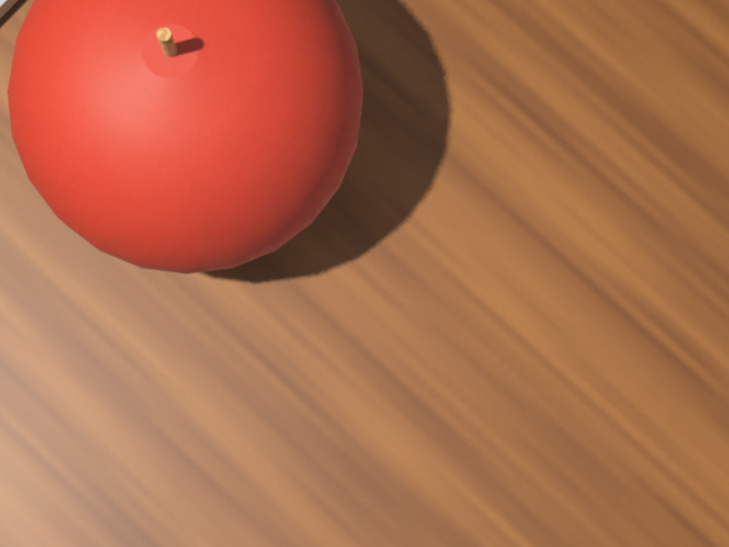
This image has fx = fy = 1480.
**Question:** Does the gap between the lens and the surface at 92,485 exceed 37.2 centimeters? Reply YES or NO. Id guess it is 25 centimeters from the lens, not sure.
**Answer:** NO.

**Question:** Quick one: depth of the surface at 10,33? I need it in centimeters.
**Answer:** Estimated at 33.4 centimeters.

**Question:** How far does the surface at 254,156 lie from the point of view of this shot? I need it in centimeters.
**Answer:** I'd estimate 27.1 centimeters.

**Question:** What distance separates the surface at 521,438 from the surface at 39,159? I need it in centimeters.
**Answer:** About 12 centimeters, straight-line.

